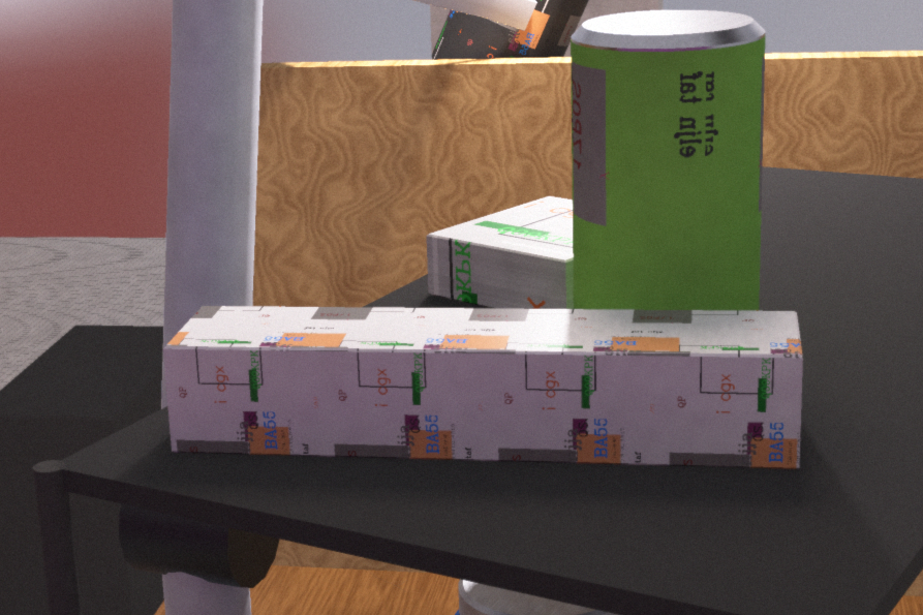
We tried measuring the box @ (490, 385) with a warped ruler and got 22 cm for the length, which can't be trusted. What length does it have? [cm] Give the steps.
Distance from the camera ≈ 56.1 cm
Endpoints: (165, 379), (801, 390)
Apparent size = √((801 - 165)² + (390 - 379)²) = 636 px
Focal length ≈ 1790 px
Real size = distance from the camera · apparent size / focal length = 56.1 · 636 / 1790 = 19.9 cm
